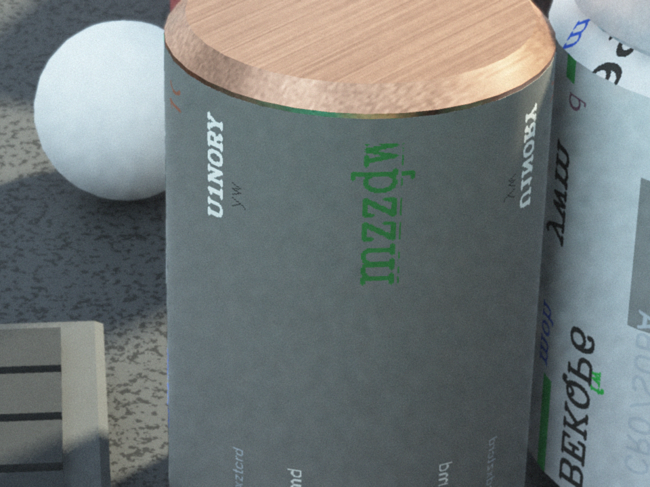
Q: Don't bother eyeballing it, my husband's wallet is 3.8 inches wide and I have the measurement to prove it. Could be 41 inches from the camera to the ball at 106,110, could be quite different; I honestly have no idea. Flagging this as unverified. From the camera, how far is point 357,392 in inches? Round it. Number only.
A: 18
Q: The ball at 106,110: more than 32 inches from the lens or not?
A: nope
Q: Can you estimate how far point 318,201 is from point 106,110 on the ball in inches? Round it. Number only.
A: 7
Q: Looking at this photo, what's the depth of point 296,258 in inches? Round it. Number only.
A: 17
